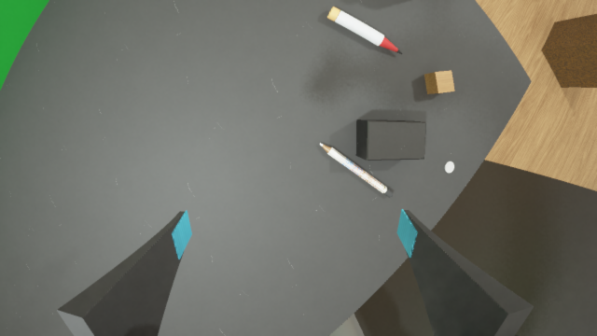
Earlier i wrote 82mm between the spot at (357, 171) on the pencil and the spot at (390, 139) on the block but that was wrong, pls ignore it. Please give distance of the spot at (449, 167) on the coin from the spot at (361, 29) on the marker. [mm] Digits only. 244
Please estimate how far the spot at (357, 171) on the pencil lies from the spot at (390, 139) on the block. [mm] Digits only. 65
